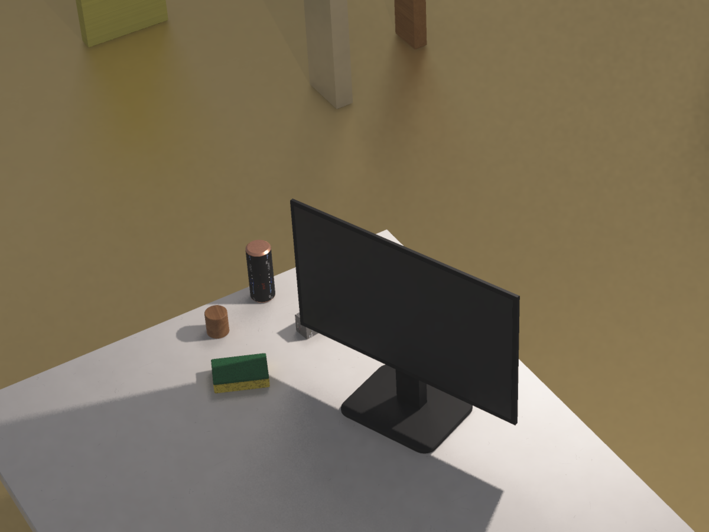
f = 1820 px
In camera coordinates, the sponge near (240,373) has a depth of 361 cm.
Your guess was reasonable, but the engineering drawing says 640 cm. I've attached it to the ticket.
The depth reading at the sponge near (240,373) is 640 cm.
